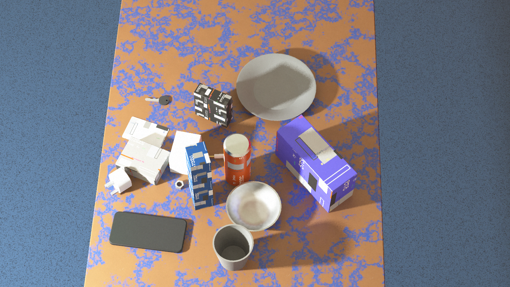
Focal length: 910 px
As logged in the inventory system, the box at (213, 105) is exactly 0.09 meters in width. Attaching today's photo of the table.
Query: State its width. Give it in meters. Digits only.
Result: 0.09
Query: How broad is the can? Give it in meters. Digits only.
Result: 0.05
